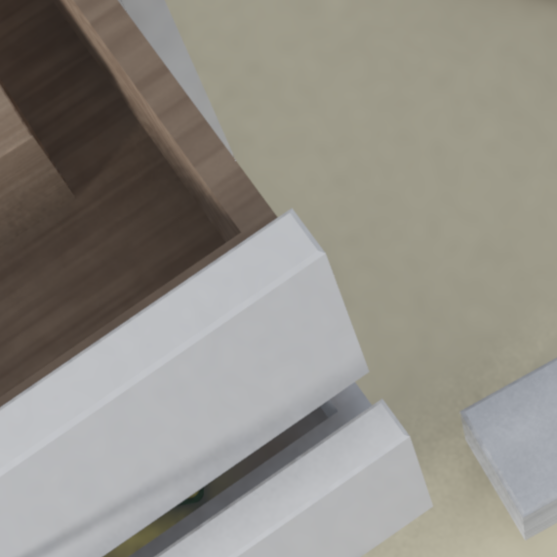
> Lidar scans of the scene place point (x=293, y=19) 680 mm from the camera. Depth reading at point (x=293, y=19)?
680 mm
